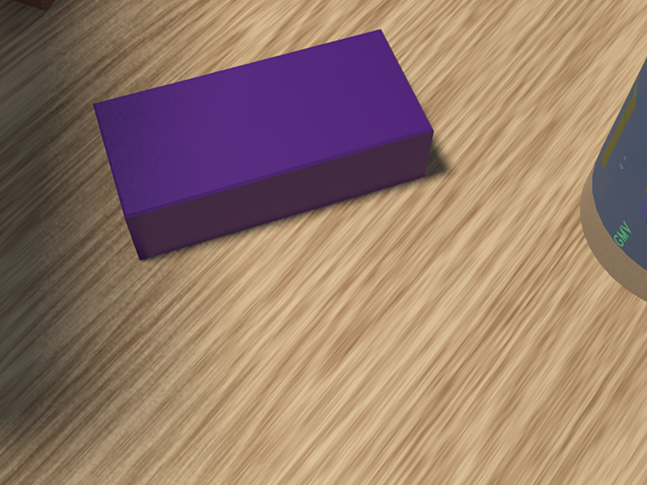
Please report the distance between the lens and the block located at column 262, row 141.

26.8 cm

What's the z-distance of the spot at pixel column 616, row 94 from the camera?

31.4 cm

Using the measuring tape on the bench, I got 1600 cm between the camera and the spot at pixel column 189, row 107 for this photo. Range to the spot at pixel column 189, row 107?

It looks closer to 27.4 cm, so I'd double-check that 1600 cm.

